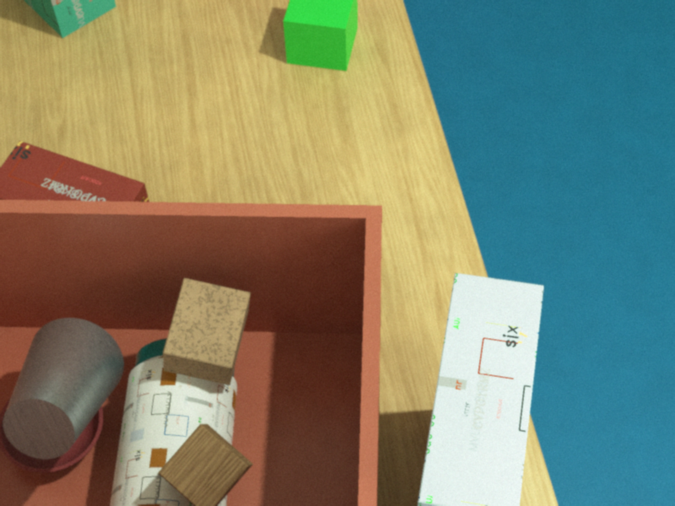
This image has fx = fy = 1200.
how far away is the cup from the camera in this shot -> Seen from the camera, the cup lies at a depth of 85.1 centimetres.
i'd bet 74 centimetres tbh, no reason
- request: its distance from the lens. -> In camera coordinates, the cup has a depth of 85.1 centimetres.
